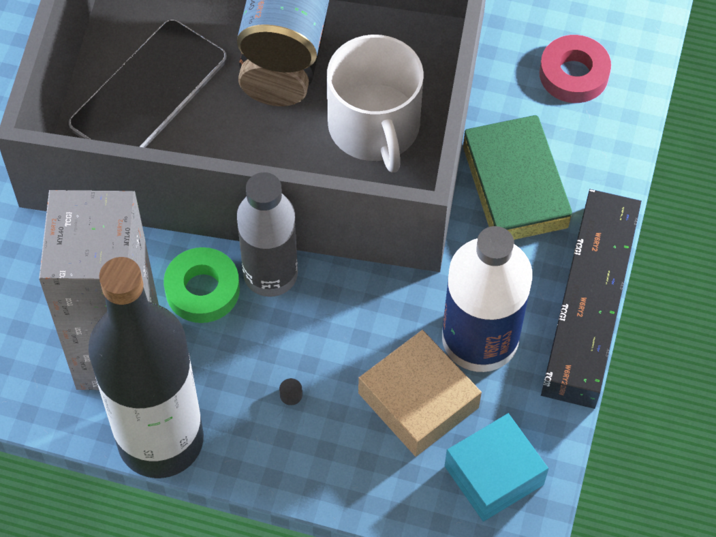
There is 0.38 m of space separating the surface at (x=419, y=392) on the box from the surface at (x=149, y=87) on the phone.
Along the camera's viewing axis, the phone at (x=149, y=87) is 1.48 m out.
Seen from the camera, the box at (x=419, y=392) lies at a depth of 1.32 m.
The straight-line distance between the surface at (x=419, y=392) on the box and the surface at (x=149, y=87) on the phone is 0.38 m.
